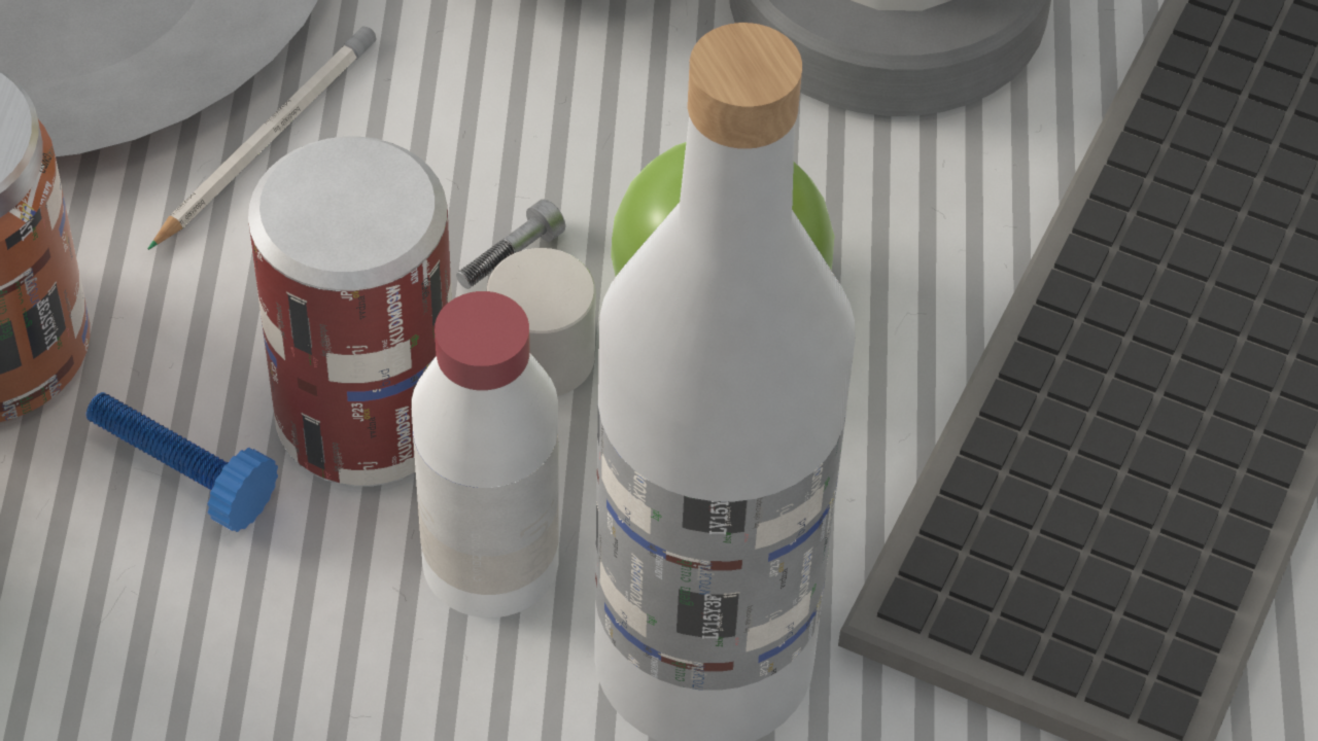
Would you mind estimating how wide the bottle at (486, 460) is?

4.7 centimeters

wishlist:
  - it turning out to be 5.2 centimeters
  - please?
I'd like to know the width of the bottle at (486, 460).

4.7 centimeters

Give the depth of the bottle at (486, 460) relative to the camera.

97.4 centimeters

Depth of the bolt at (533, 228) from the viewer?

114 centimeters

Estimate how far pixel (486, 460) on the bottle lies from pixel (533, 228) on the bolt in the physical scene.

18.6 centimeters

